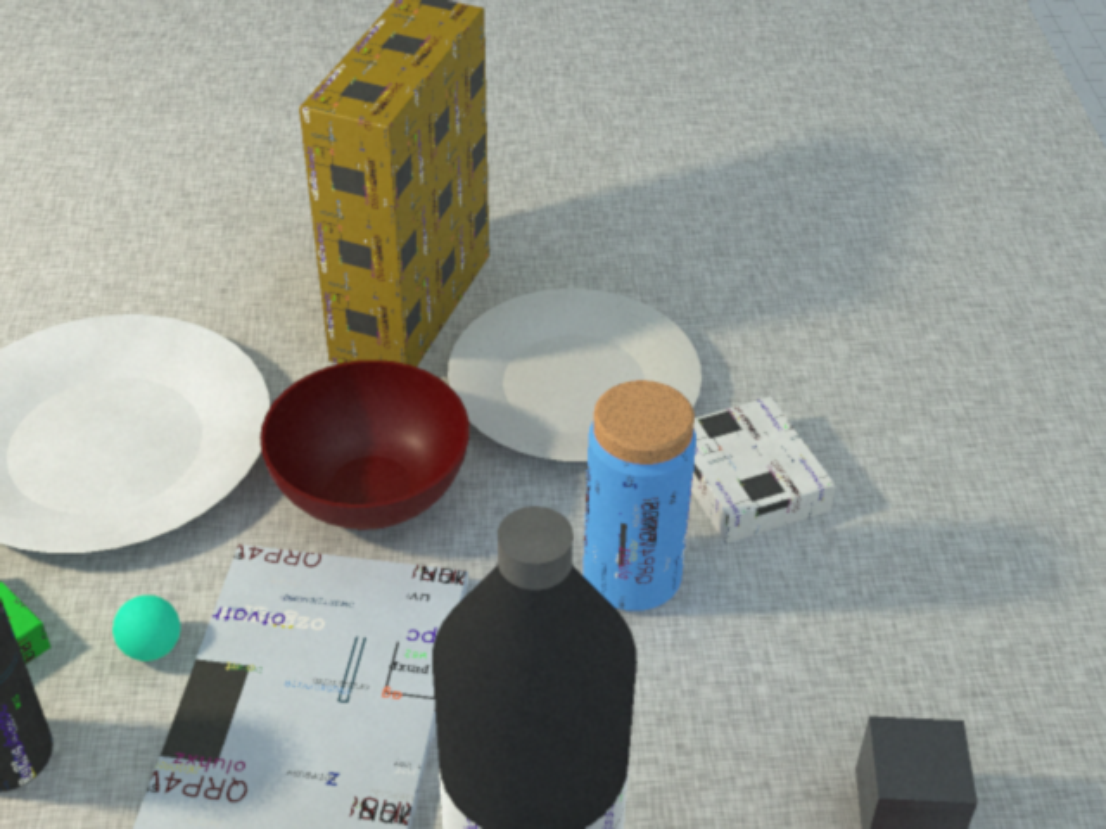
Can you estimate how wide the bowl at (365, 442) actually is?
13.4 centimeters

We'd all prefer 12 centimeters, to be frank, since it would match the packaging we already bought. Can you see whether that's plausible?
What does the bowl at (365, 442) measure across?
13.4 centimeters

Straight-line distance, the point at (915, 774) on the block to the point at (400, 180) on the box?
48.6 centimeters

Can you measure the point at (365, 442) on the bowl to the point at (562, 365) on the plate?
15.9 centimeters

